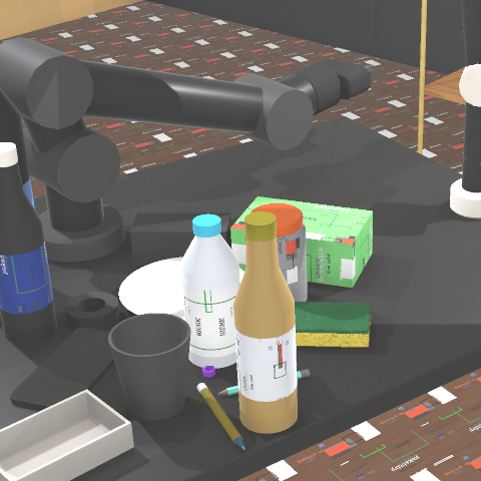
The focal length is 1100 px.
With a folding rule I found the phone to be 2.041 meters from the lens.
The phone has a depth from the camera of 2.041 meters.
